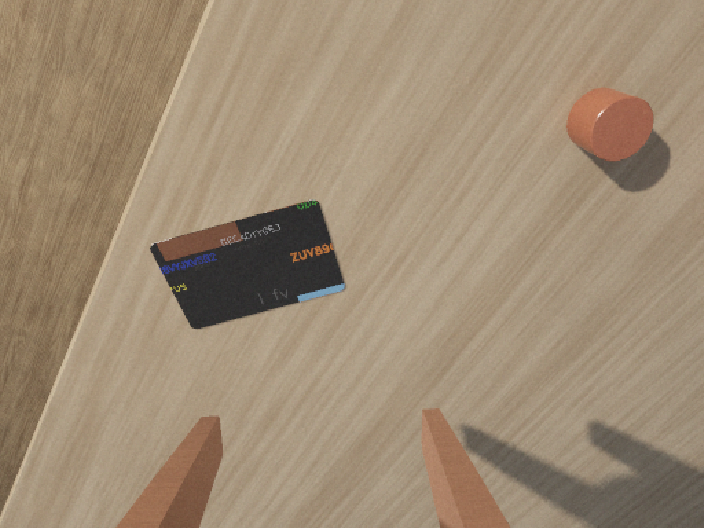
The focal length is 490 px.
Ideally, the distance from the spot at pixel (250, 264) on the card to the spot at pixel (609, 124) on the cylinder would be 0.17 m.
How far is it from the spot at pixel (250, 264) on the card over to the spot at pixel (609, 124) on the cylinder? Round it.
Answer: 0.18 m
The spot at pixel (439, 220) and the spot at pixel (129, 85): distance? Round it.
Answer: 0.85 m
